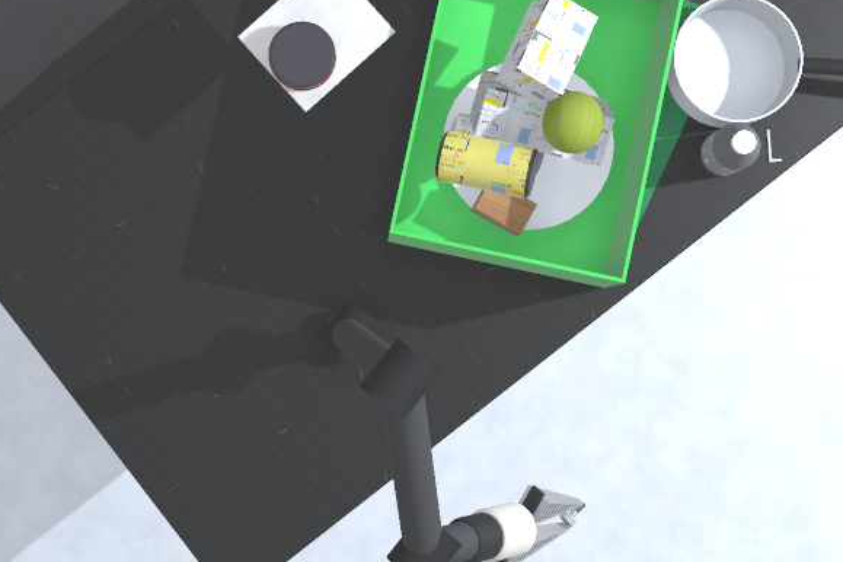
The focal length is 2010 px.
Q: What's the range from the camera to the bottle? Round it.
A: Approx. 2.6 m
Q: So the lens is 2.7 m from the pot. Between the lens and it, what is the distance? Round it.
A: 2.7 m
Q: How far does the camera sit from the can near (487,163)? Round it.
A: Approx. 2.5 m
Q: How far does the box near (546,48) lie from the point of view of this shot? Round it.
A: Approx. 2.5 m
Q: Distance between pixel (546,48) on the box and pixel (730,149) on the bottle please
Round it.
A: Approx. 0.3 m
